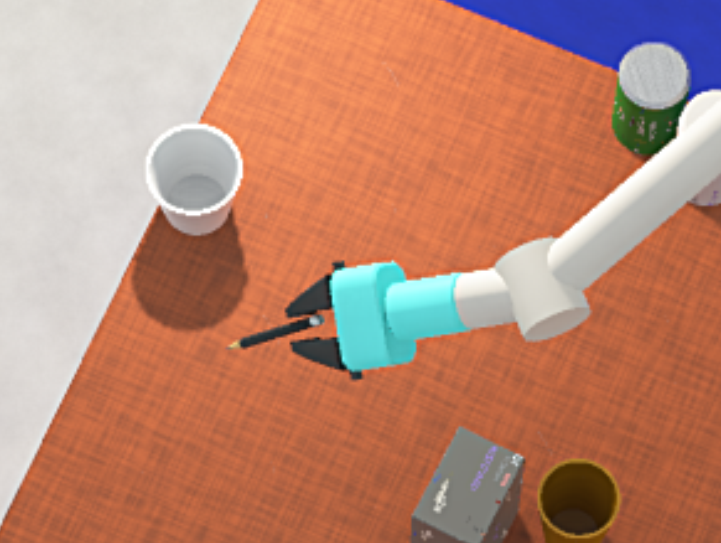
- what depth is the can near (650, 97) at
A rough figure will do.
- 391 cm
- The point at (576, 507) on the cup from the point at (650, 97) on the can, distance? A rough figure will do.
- 38 cm
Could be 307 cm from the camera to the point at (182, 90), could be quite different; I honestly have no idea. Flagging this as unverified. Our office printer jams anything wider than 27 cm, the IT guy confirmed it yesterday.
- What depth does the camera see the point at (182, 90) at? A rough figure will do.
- 504 cm
